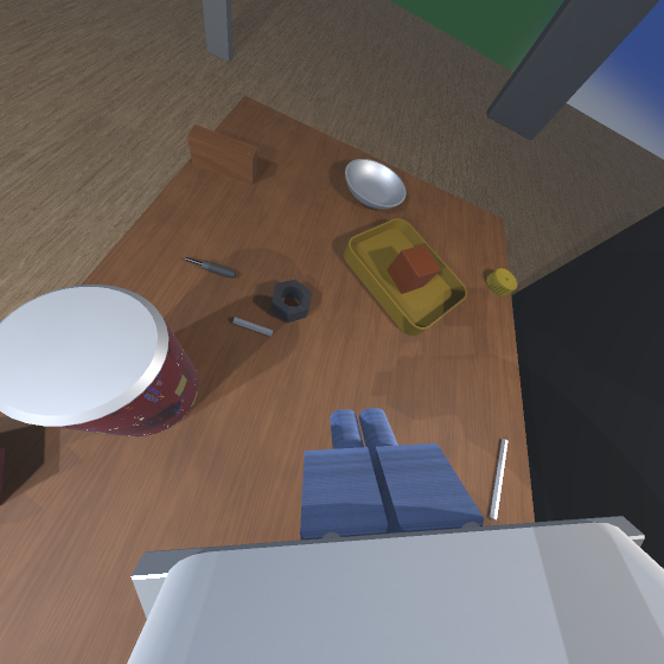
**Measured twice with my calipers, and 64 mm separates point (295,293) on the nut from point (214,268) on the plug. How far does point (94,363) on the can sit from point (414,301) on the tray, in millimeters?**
Straight line: 229 mm.

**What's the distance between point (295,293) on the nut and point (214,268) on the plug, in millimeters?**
I get 64 mm.

